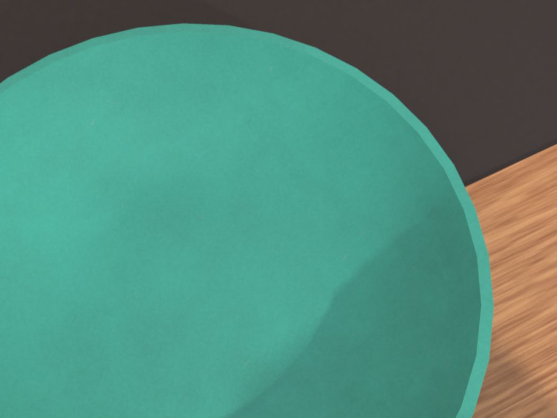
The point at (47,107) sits 21.4cm from the camera.
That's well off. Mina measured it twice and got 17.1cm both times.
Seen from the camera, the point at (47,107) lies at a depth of 17.1cm.
